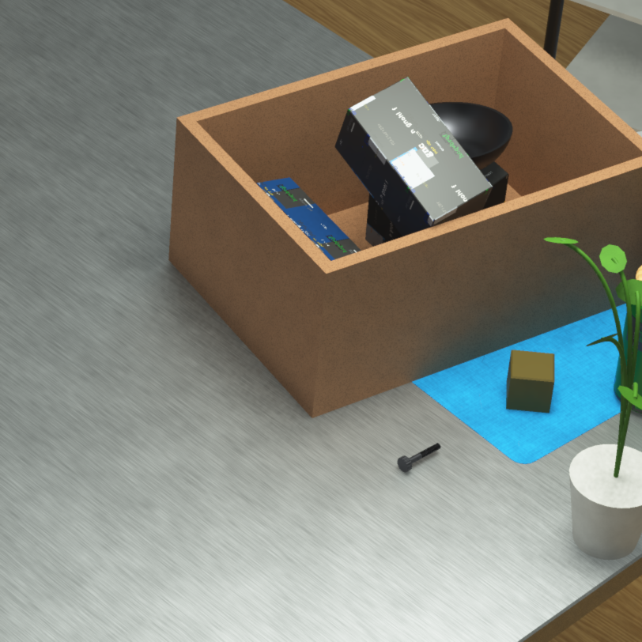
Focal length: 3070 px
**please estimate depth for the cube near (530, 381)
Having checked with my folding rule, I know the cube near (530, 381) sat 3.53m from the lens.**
3.53m.

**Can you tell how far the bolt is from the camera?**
3.45m.

